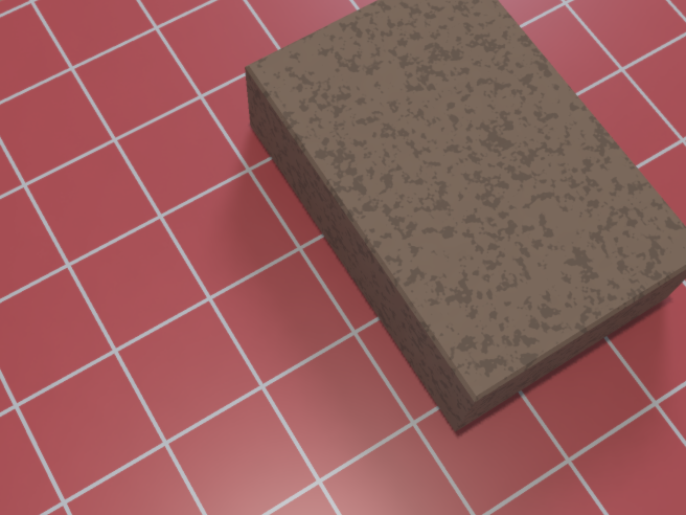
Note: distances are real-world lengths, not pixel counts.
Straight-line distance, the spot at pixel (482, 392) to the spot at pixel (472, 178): 4.8 centimetres.
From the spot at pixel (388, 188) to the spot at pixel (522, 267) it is 3.3 centimetres.
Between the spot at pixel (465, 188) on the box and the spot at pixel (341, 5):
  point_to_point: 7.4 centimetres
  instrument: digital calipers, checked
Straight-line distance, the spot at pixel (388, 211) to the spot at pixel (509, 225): 2.4 centimetres.
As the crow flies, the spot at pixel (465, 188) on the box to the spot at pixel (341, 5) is 7.4 centimetres.
